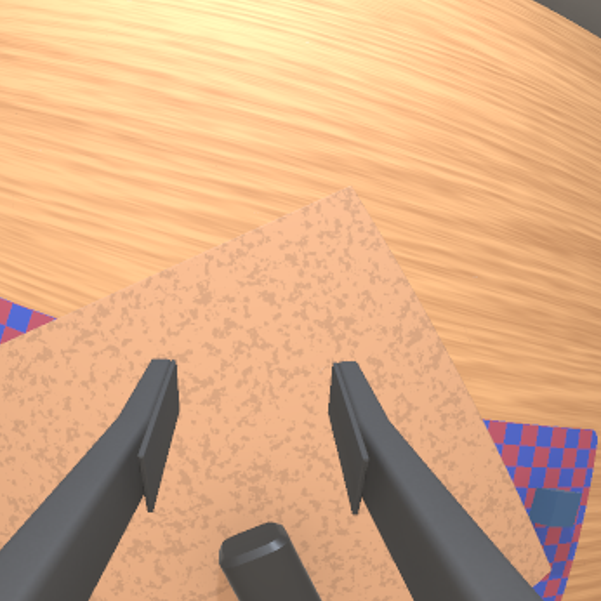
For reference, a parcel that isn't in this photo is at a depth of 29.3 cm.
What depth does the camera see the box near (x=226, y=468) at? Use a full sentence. The distance from the camera to the box near (x=226, y=468) is 17.8 cm.
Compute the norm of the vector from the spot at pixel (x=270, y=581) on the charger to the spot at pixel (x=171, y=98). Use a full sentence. The straight-line distance between the spot at pixel (x=270, y=581) on the charger and the spot at pixel (x=171, y=98) is 30.7 cm.
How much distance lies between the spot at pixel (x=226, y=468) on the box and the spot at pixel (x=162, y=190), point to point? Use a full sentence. The 3D distance between the spot at pixel (x=226, y=468) on the box and the spot at pixel (x=162, y=190) comes to 18.8 cm.
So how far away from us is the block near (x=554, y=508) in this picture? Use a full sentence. Seen from the camera, the block near (x=554, y=508) lies at a depth of 26.2 cm.
